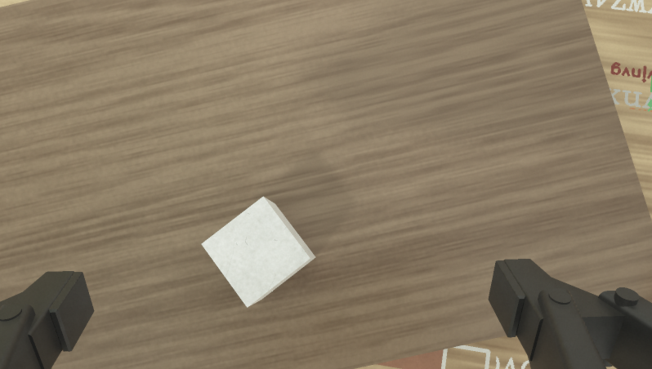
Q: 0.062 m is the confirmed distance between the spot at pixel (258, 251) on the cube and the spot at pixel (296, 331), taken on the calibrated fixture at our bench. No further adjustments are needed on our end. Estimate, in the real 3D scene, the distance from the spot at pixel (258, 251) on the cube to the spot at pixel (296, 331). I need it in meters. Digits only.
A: 0.062
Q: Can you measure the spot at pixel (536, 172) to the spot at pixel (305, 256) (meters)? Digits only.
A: 0.143
